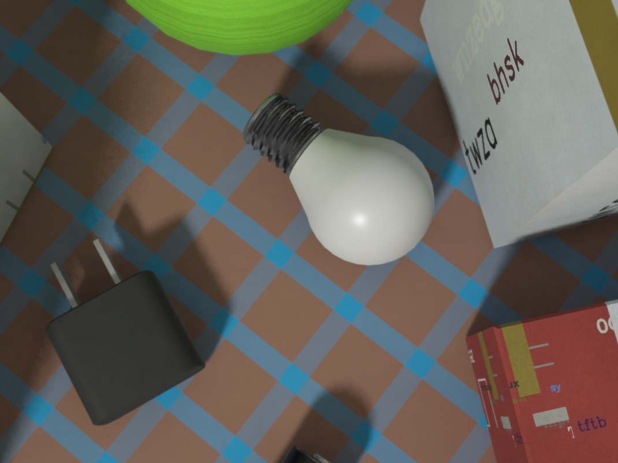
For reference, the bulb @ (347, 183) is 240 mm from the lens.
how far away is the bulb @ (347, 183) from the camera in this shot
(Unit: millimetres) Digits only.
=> 240
